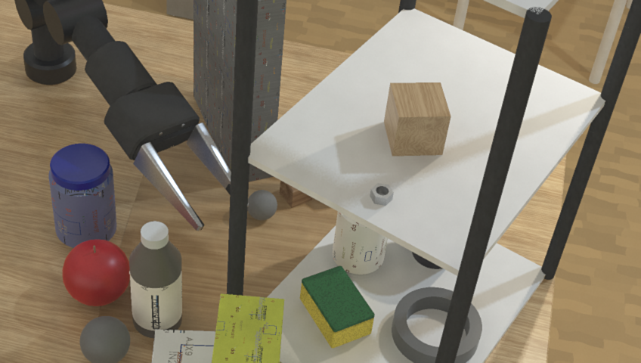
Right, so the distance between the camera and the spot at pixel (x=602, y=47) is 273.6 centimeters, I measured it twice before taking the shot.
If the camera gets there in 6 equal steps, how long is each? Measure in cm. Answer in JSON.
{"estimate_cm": 45.6}
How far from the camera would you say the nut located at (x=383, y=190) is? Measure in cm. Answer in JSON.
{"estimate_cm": 106.9}
